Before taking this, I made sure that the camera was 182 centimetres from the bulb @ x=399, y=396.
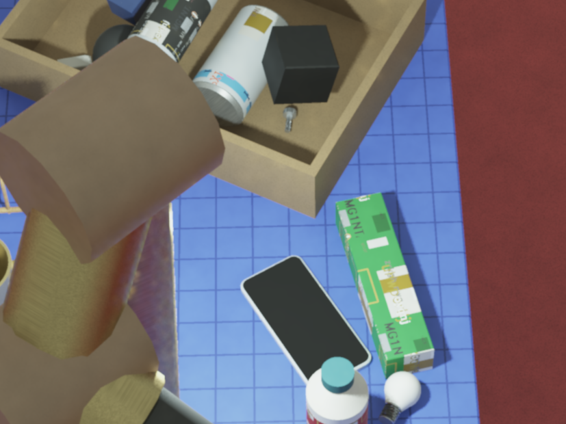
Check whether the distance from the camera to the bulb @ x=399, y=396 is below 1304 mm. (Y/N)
N.
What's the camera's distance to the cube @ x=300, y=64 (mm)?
~1940 mm.
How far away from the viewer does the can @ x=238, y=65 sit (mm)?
~1995 mm.
